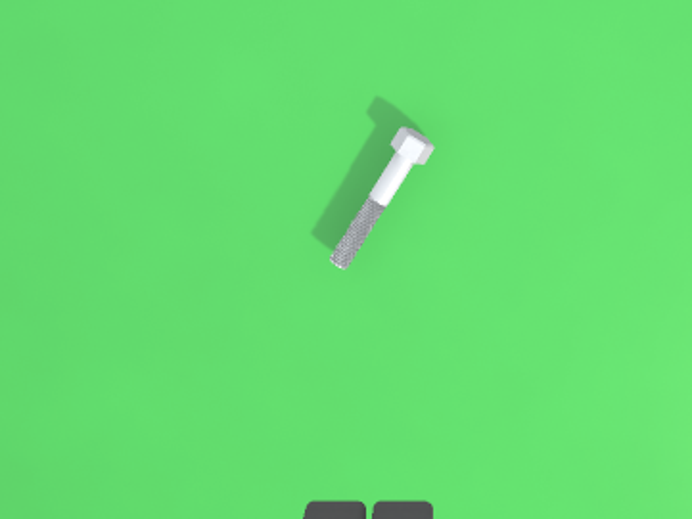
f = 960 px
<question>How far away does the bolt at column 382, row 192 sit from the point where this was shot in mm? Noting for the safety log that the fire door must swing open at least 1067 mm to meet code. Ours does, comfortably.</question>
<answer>261 mm</answer>
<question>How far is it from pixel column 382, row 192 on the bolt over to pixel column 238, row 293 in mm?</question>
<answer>55 mm</answer>
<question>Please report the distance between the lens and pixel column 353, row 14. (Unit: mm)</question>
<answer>254 mm</answer>
